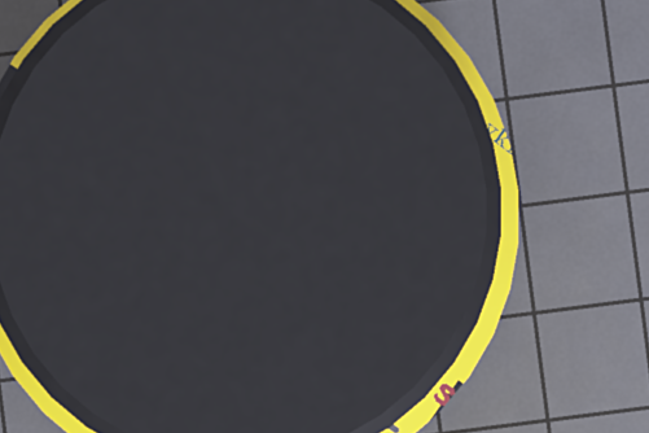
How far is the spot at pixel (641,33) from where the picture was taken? The depth of the spot at pixel (641,33) is 682 mm.
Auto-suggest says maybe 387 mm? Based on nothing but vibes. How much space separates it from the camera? The spot at pixel (641,33) is at a depth of 682 mm.
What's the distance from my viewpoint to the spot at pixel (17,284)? The z-distance from the camera to the spot at pixel (17,284) is 561 mm.
